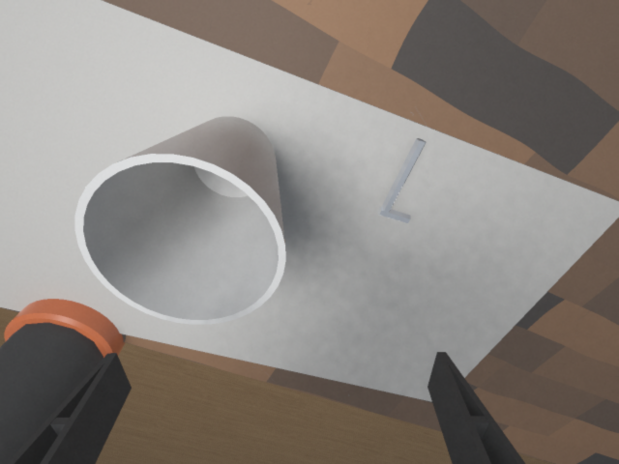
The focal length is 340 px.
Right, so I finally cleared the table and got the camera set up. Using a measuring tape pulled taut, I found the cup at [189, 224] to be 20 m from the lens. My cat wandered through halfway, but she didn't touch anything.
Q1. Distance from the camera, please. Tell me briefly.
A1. That 20 m doesn't fit this picture. I'd estimate 20 cm.

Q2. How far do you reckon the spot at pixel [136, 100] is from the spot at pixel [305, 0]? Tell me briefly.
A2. I'd say 11.5 cm.

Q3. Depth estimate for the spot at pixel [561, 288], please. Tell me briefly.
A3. Roughly 29.2 cm.

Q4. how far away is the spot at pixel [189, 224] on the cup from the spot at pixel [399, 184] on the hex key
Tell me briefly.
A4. About 13.9 cm, straight-line.

